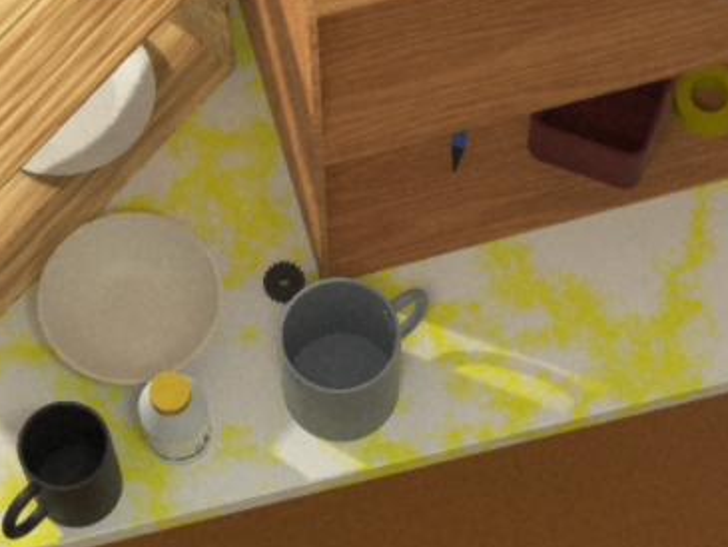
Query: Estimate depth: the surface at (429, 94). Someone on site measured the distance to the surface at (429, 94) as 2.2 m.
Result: 2.2 m
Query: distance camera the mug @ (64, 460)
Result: Roughly 2.4 m
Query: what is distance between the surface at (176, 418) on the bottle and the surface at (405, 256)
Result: Roughly 0.3 m
